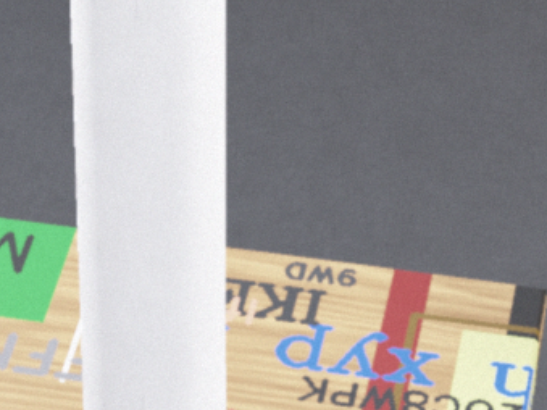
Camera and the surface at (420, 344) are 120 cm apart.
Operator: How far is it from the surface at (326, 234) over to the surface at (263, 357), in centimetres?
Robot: 117.2 cm
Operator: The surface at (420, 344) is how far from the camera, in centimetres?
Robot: 120 cm
